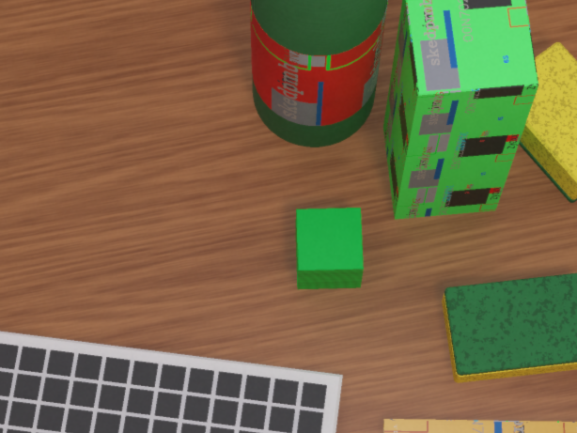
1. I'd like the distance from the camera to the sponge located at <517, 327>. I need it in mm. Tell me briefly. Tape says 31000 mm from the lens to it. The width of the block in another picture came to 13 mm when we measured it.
About 1206 mm, going by the photo. Is 31000 mm a typo?
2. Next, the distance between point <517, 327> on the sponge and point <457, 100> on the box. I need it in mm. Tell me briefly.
Around 207 mm.
